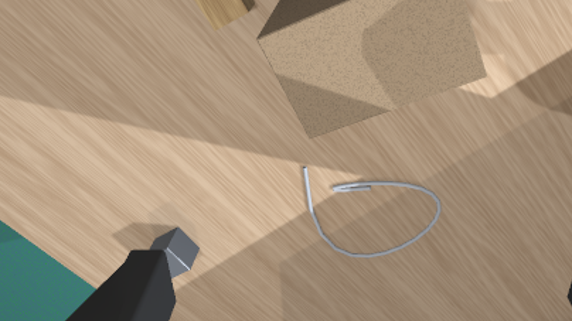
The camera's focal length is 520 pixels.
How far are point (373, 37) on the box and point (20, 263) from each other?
157.7 cm.
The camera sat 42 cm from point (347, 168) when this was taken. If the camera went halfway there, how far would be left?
21 cm.
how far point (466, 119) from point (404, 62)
12.1 cm.
